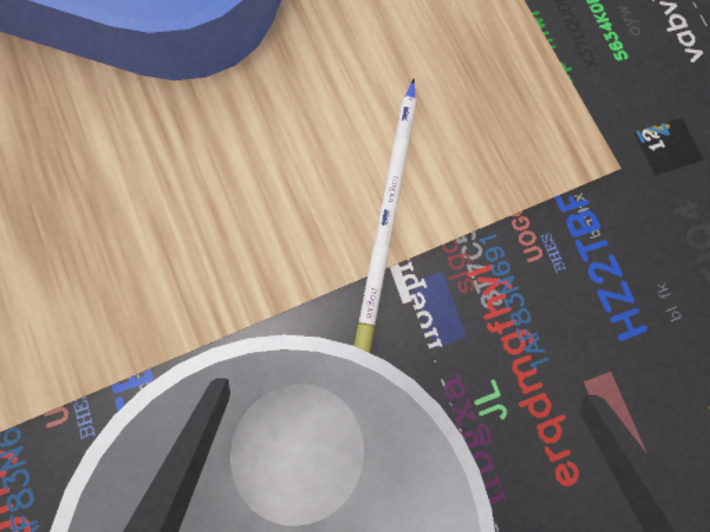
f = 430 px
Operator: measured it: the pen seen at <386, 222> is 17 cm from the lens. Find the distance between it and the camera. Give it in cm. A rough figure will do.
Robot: 17 cm
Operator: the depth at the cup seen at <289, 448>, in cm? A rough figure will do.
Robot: approx. 15 cm
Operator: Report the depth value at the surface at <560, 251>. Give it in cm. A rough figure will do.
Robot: approx. 18 cm
